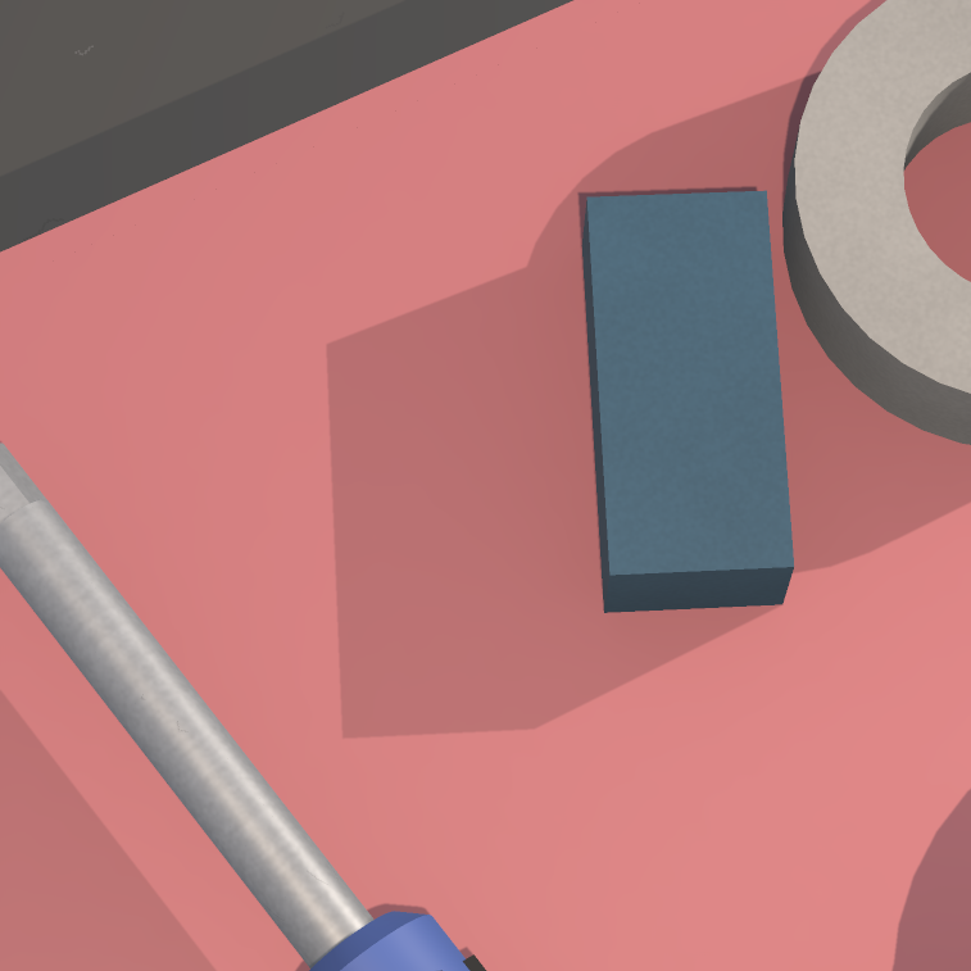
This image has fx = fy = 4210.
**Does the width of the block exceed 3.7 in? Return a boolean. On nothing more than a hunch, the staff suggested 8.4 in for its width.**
false

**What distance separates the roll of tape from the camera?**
around 20.5 in

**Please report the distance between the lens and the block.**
around 20.4 in

